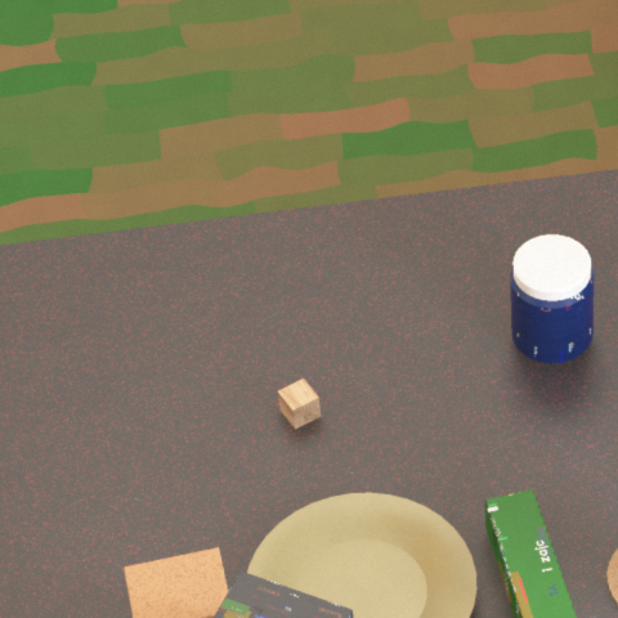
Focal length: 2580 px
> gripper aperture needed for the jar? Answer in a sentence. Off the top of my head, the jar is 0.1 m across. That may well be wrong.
It's about 0.07 m across.
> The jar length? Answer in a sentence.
I make the jar about 0.12 m.
